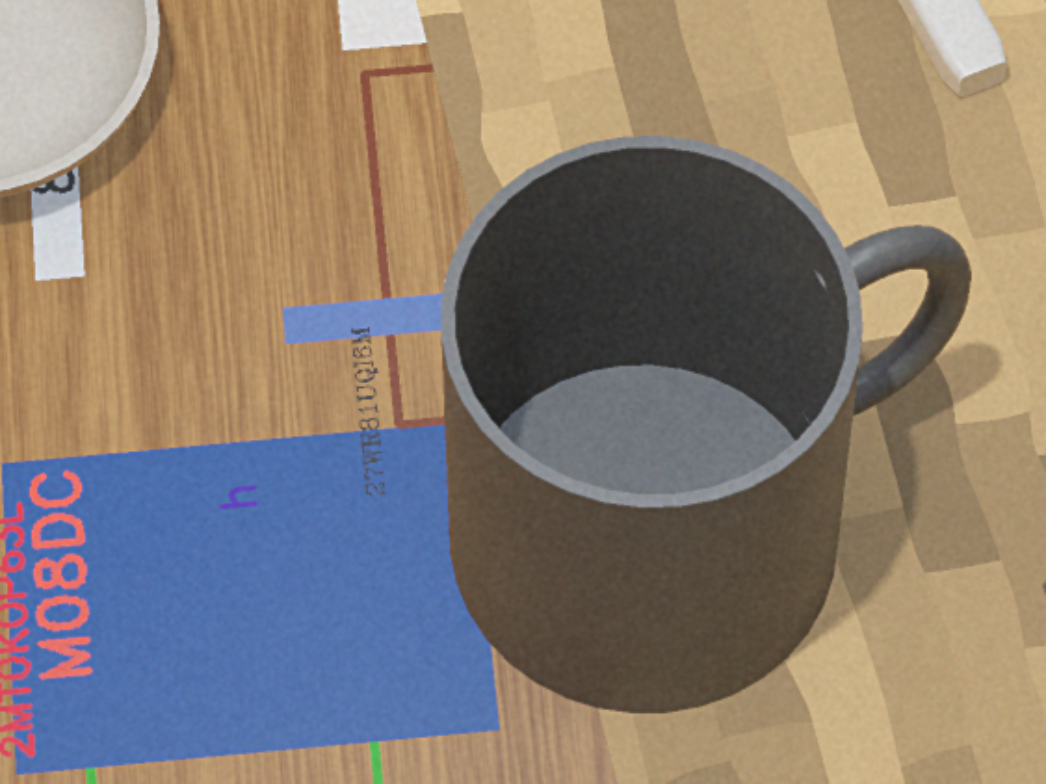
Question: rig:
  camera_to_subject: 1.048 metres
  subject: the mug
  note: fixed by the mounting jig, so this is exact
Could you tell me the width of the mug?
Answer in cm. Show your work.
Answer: Distance: about 104.8 cm (your figure)
Endpoints: (441, 314), (840, 505)
Size in pixels = sqrt((840 - 441)^2 + (505 - 314)^2) = 442 px
Focal length: about 4780 px
Physical size = distance * size in pixels / focal length = 104.8 * 442 / 4780 = 9.7 cm
